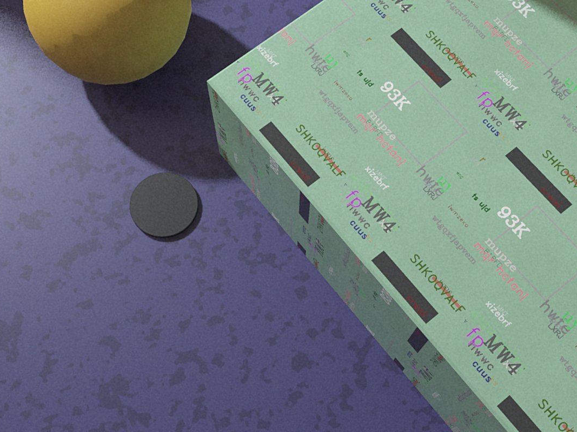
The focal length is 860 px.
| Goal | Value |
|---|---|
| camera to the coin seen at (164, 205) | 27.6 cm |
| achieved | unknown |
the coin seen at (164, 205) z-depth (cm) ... 31.3
